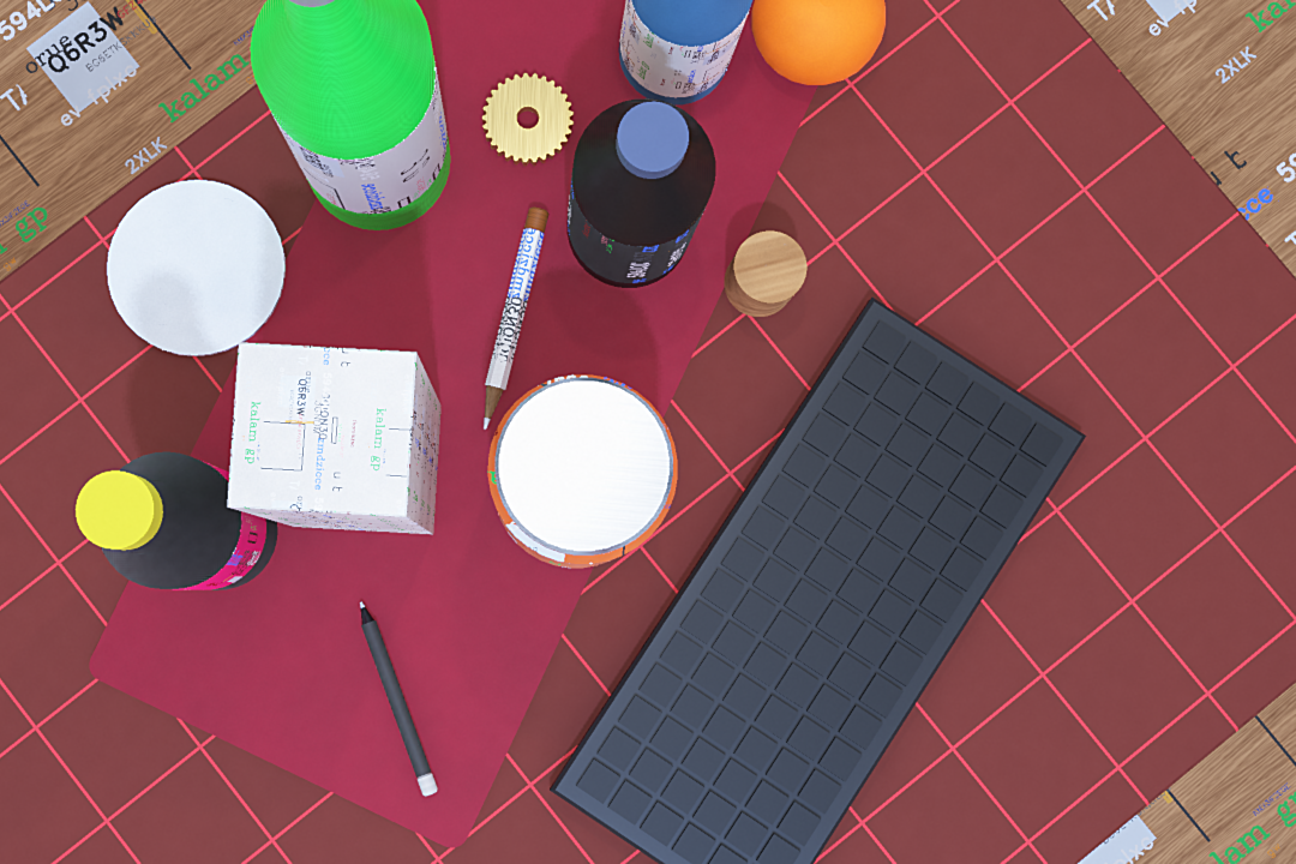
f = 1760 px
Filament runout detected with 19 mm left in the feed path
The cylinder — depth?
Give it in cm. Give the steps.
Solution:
True span ≈ 4.5 cm
Edge pixels: (733, 304), (795, 242)
Span in the image = √((795 − 733)² + (304 − 242)²) = 88 px
Depth = focal length × true span / span in the image = 1760 × 4.5 / 88 = 90.0 cm
